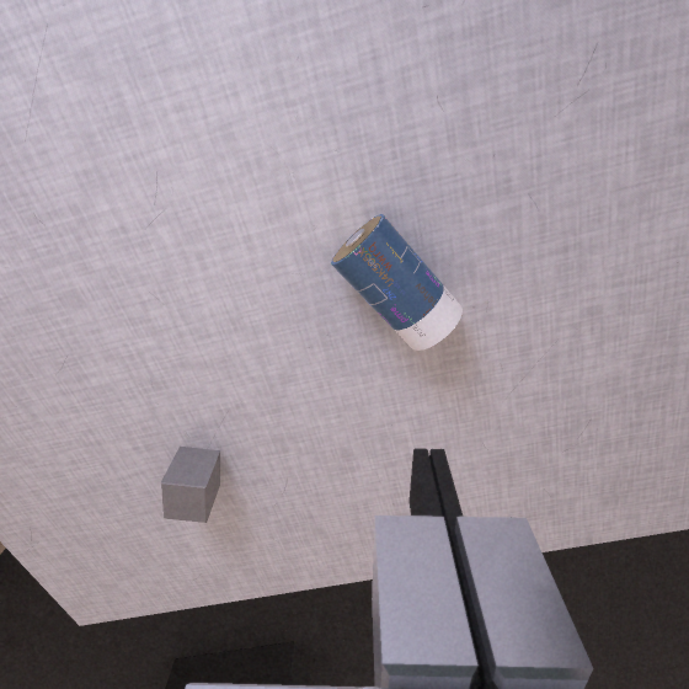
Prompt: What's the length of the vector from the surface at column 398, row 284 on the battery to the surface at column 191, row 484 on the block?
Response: Roughly 16.8 cm.

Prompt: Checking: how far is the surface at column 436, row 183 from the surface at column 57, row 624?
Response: Roughly 257.8 cm.

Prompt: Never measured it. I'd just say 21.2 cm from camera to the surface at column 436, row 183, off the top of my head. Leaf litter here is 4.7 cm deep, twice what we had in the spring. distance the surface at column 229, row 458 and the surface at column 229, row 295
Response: Roughly 11.5 cm.

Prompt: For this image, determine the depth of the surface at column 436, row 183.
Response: Roughly 19.8 cm.

